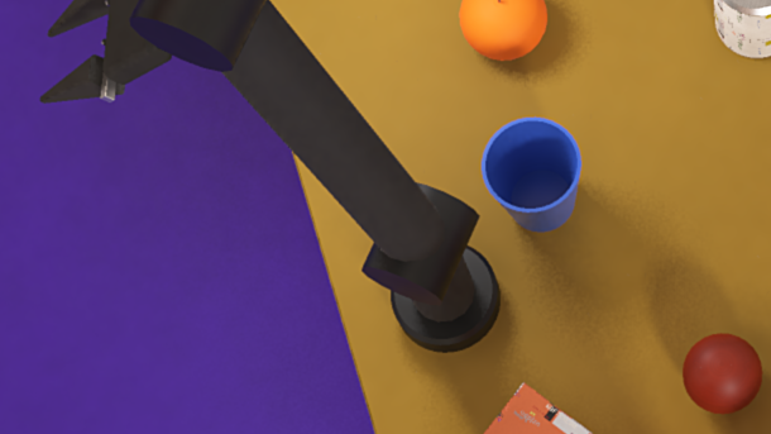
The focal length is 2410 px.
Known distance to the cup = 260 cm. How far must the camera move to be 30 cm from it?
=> 230 cm
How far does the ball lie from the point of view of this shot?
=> 244 cm
